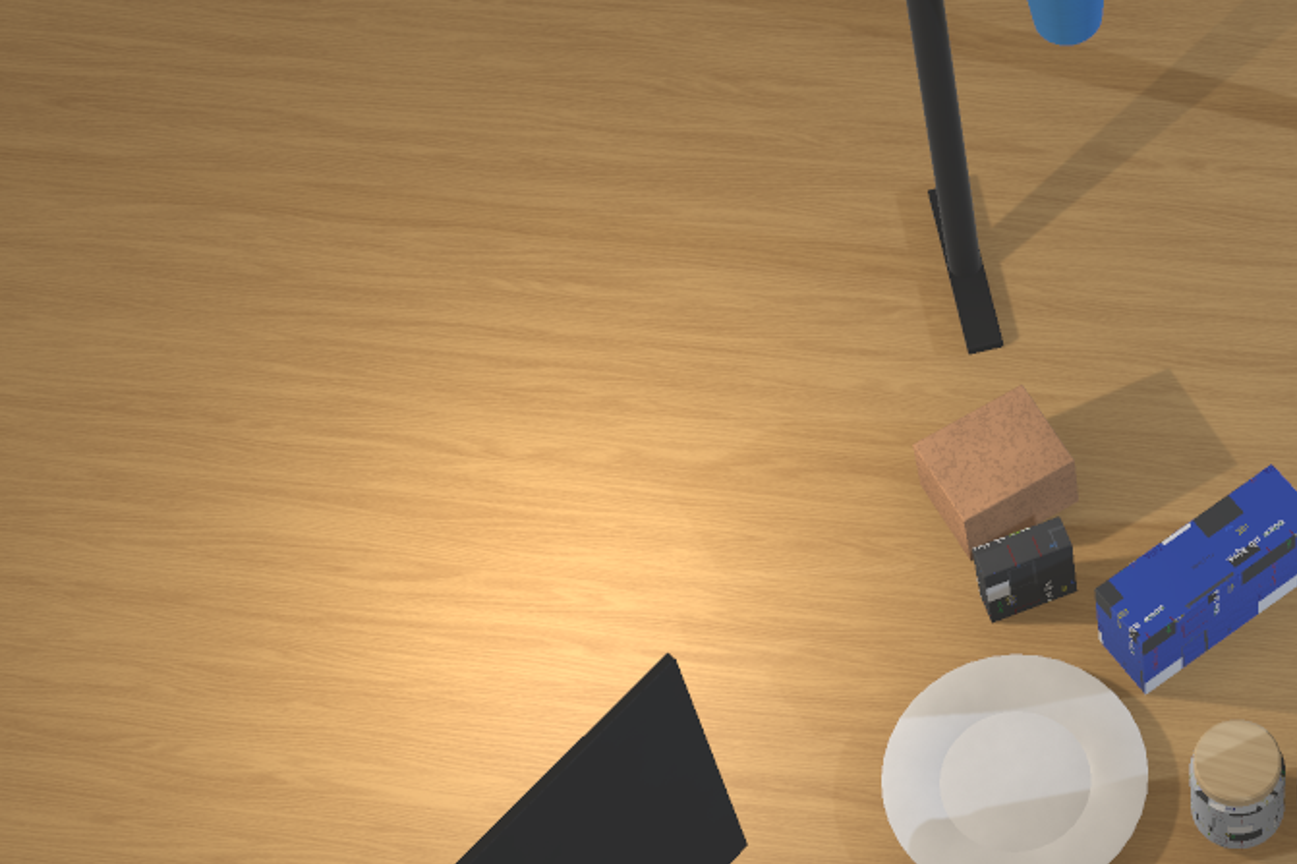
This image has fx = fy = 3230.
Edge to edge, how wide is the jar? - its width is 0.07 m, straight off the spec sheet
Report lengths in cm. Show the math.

Real size ≈ 7.0 cm (from the question)
So the width is 7.0 cm.
